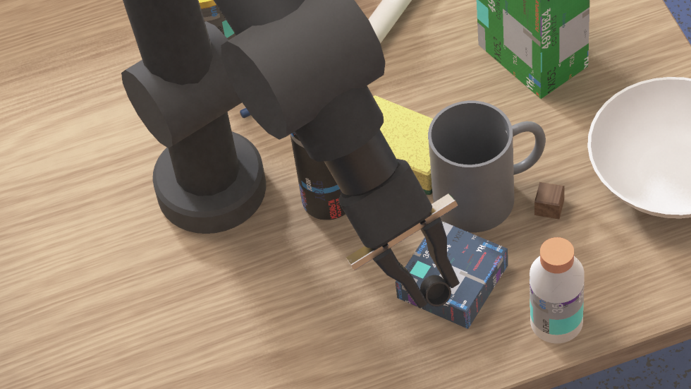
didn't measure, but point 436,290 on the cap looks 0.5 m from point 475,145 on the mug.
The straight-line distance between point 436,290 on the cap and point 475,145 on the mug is 0.4 m.
